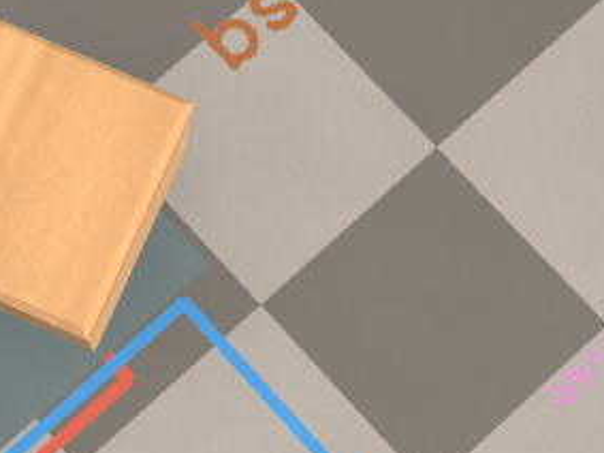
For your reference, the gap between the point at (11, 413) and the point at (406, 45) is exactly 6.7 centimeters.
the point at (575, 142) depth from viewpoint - 11.7 centimeters.
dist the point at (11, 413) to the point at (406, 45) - 6.7 centimeters.
